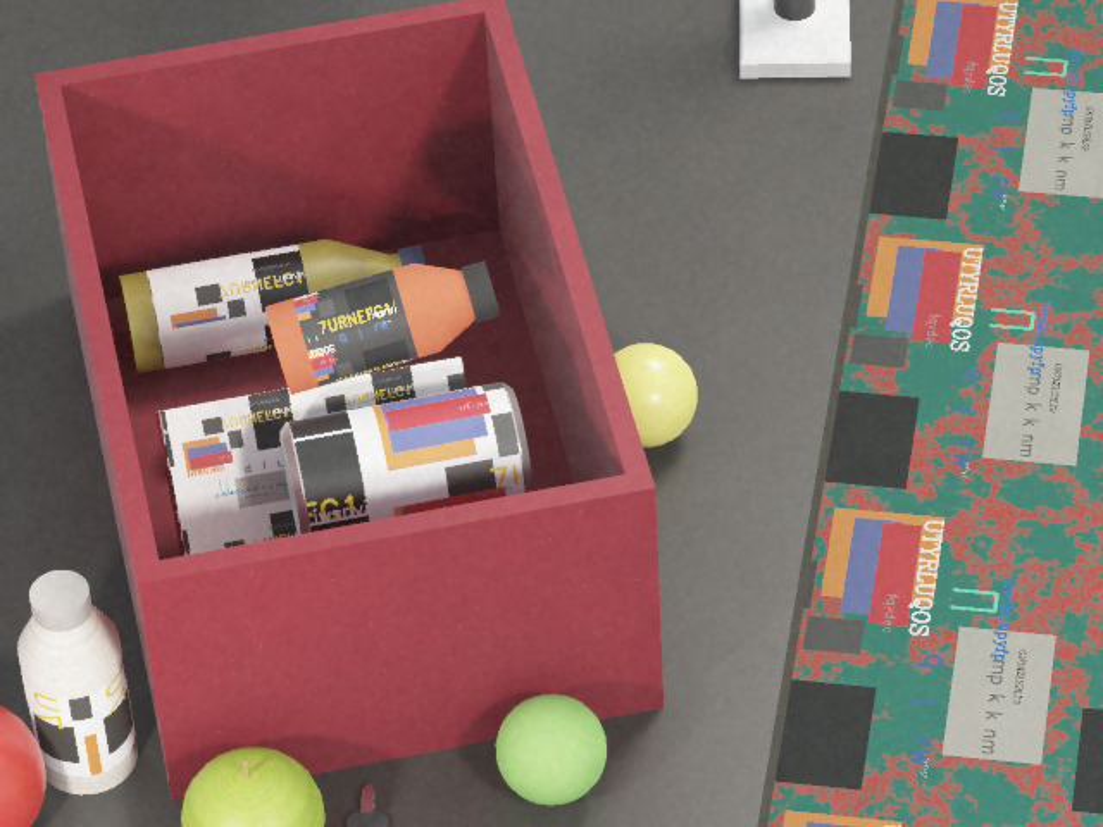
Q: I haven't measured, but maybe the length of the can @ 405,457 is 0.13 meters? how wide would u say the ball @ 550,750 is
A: roughly 0.06 meters
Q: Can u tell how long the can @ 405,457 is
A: roughly 0.12 meters
